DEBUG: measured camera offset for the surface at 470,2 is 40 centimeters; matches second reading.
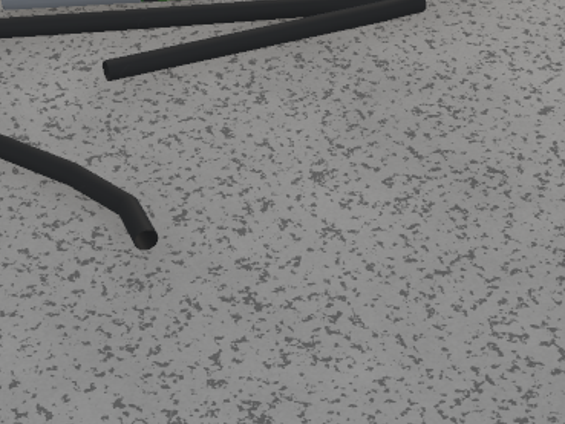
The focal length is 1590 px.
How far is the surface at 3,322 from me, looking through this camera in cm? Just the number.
29.9
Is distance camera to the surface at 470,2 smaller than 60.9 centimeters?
yep
